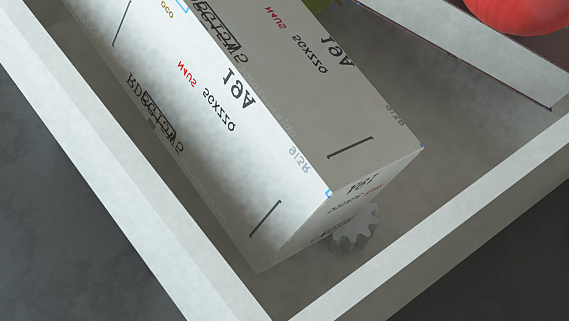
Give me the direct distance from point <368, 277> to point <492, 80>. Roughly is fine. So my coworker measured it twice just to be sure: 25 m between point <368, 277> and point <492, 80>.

About 25 cm, going by the photo. Is 25 m a typo?

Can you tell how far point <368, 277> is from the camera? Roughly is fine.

28 cm.

